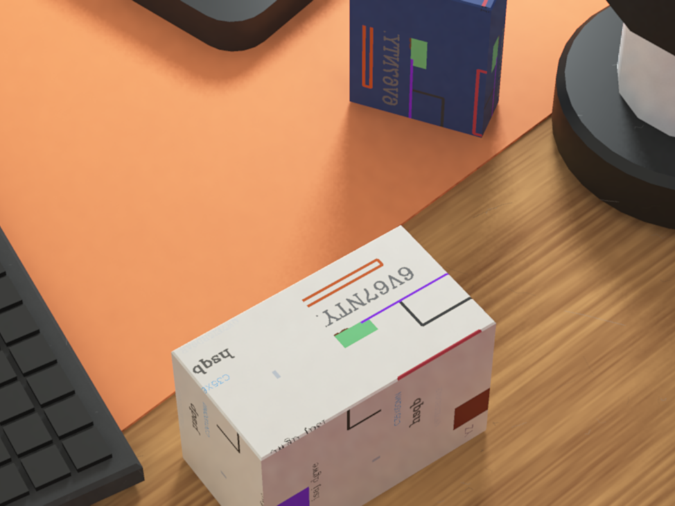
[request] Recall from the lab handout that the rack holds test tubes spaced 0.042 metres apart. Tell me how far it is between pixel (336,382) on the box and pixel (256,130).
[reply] Around 0.226 metres, point to point.
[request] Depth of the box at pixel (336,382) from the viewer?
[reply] 0.791 metres or so.
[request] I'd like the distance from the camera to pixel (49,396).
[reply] It's roughly 0.859 metres from the lens.
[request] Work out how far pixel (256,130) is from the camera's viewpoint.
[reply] Roughly 0.982 metres from the viewpoint.
